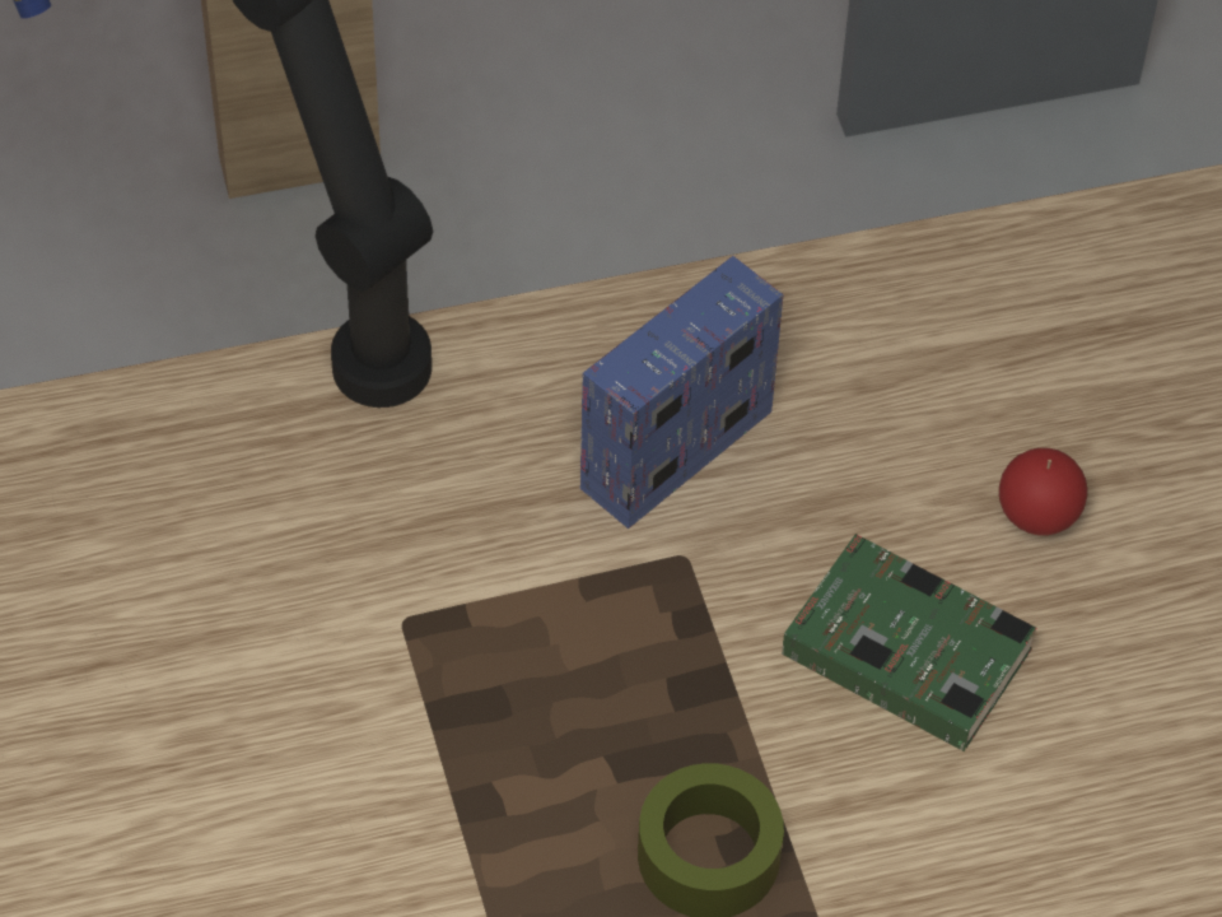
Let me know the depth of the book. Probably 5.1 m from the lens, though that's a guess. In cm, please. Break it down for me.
Physical size ≈ 17.8 cm
Edges: (815, 590), (1004, 691)
Apparent size = sqrt((1004 - 815)^2 + (691 - 590)^2) = 214 px
Focal length ≈ 3300 px
Depth = focal length * physical size / apparent size = 3300 * 17.8 / 214 = 274.5 cm
